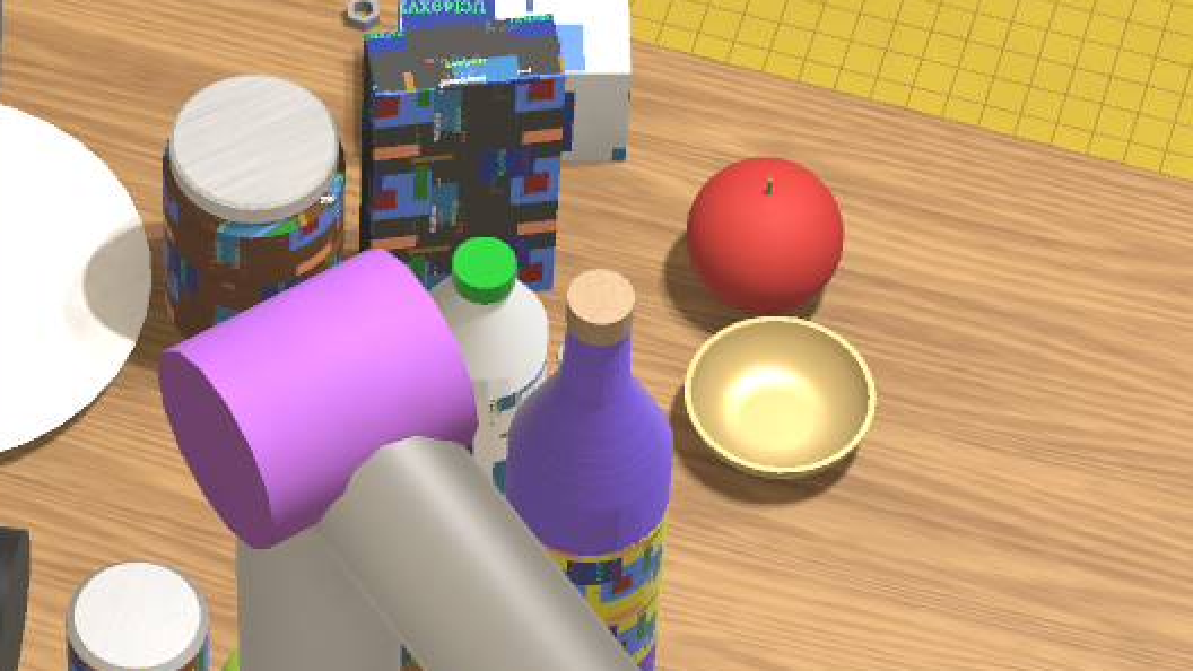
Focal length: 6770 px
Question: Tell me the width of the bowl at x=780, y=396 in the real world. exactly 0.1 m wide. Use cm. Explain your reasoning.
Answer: Physical size = 10.0 cm (from the question)
So the width is 10.0 cm.
